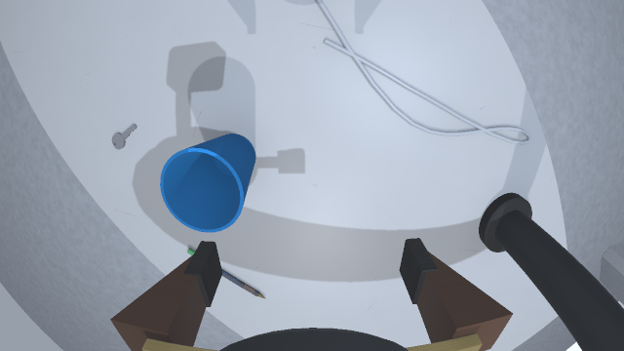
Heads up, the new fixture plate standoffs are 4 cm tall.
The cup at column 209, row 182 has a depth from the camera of 28 cm.
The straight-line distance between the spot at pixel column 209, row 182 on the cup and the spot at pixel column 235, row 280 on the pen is 16 cm.
